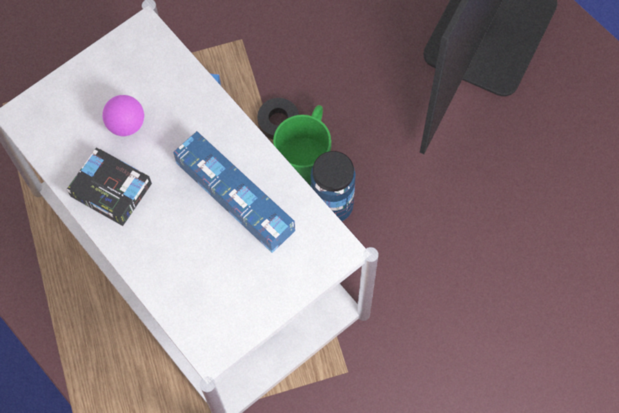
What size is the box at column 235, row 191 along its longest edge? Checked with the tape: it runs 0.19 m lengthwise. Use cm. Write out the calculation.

Real size = 19.0 cm (your figure)
No estimate is needed, so the answer is 19.0 cm.
